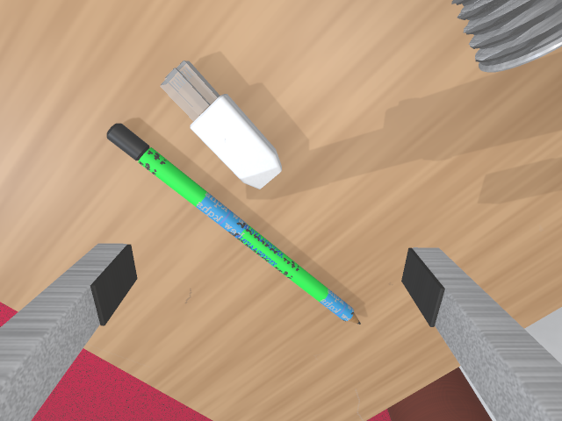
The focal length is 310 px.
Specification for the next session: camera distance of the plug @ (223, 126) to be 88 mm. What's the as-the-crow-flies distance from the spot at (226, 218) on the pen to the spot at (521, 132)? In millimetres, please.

119 mm

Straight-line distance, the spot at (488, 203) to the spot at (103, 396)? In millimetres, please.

1448 mm

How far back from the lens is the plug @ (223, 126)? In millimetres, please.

103 mm

